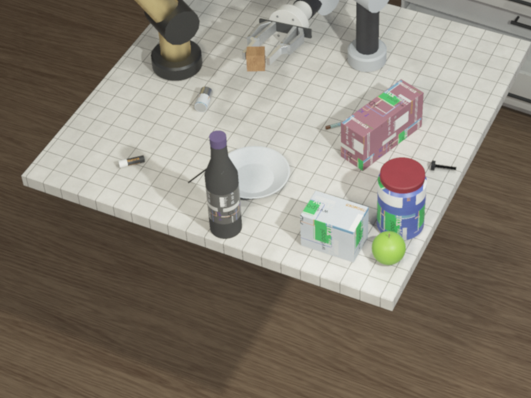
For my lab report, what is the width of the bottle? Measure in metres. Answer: 0.06
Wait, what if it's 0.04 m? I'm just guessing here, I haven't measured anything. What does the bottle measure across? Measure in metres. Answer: 0.06
